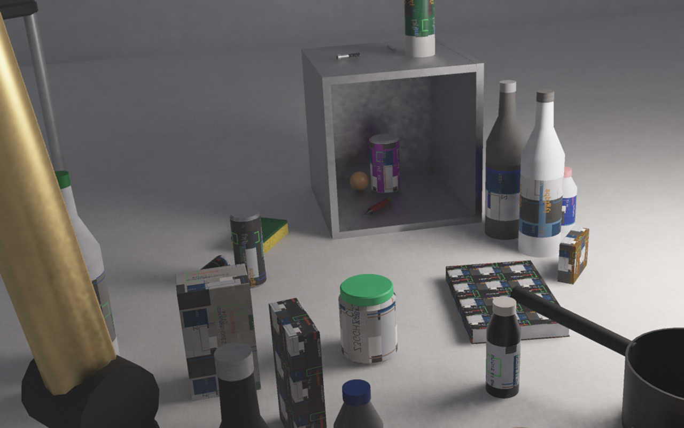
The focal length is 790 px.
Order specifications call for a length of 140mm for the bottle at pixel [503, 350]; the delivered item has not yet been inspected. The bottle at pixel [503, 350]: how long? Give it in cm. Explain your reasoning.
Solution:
Distance from the camera ≈ 104.2 cm
Endpoints: (502, 398), (504, 296)
Size in pixels = sqrt((504 - 502)^2 + (398 - 296)^2) = 102 px
Physical size = distance from the camera * size in pixels / focal length = 104.2 * 102 / 790 = 13.5 cm
